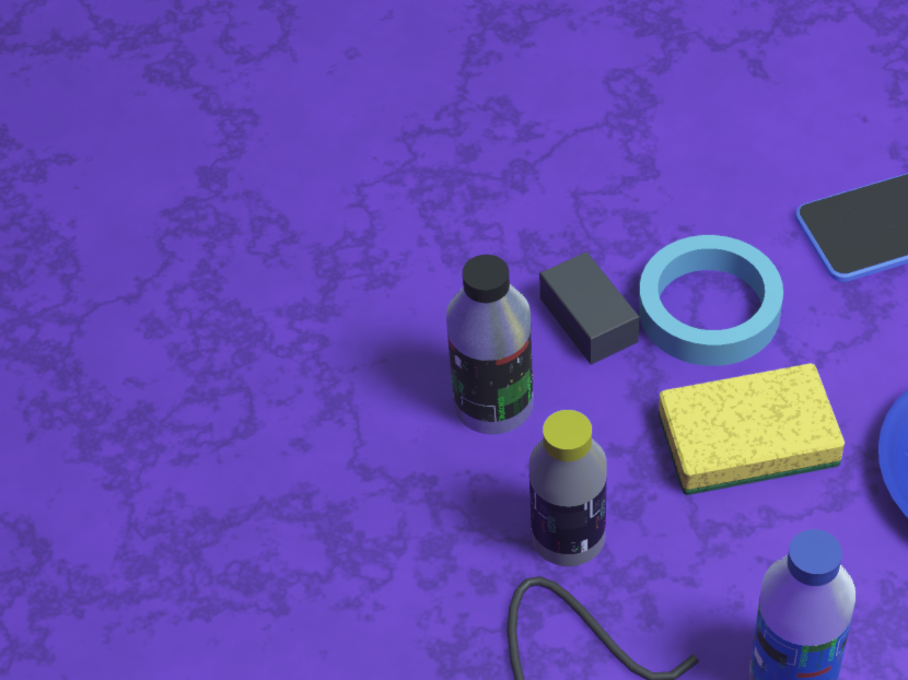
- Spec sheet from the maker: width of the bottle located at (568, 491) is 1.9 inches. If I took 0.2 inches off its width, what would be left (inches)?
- 1.7 inches
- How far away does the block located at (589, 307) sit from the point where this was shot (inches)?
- 54.6 inches
